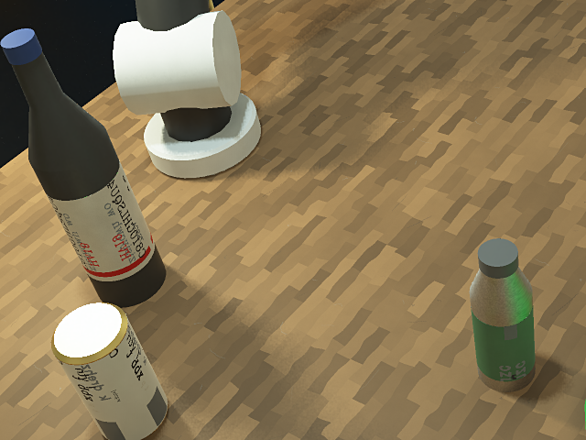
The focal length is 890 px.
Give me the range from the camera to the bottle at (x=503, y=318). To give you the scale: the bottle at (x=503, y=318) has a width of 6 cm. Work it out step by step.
Actual span: about 6.0 cm (your figure)
Opposite edges: (471, 316), (533, 313)
Apparent span = sqrt((533 - 471)^2 + (316 - 313)^2) = 62 px
Depth = focal length * actual span / apparent span = 890 * 6.0 / 62 = 86.1 cm
